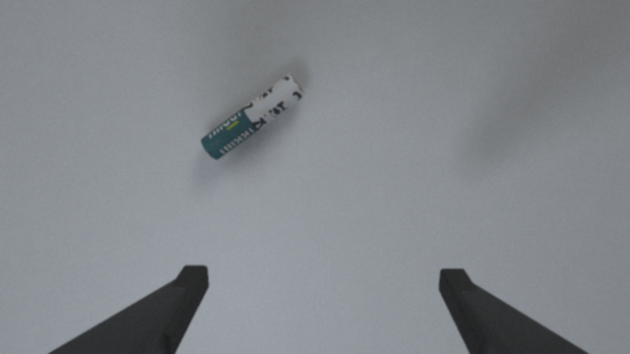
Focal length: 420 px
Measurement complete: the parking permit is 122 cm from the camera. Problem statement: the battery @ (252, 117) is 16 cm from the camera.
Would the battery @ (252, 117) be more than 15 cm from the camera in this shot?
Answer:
Yes
